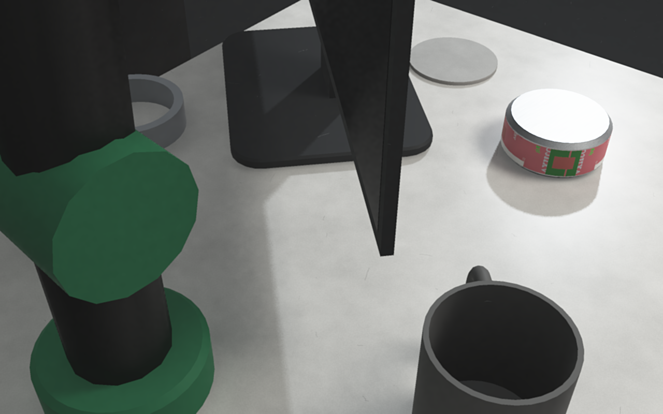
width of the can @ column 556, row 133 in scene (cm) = 8.2
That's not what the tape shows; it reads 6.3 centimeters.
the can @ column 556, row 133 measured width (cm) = 6.3
